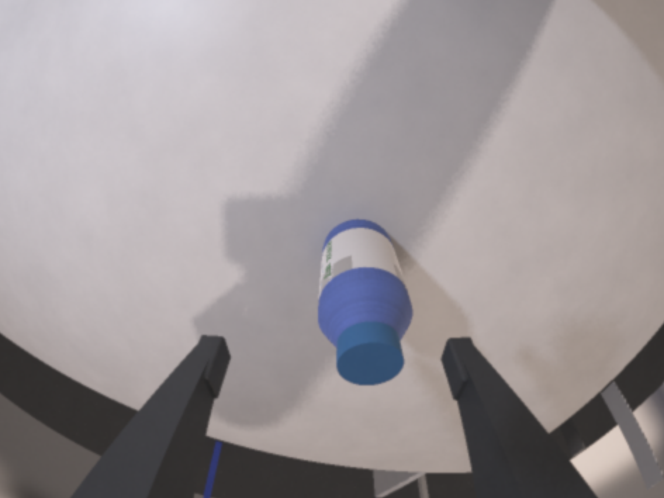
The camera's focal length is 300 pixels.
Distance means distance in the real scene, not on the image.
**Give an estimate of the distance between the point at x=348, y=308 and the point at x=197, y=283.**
They're about 0.15 m apart.

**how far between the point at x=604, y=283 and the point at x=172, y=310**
Just about 0.43 m.

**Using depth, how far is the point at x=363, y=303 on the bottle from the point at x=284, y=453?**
Around 0.39 m.

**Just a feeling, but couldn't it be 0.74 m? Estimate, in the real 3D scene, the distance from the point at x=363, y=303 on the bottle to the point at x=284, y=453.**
~0.39 m

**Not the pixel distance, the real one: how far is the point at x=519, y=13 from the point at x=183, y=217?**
About 0.27 m.

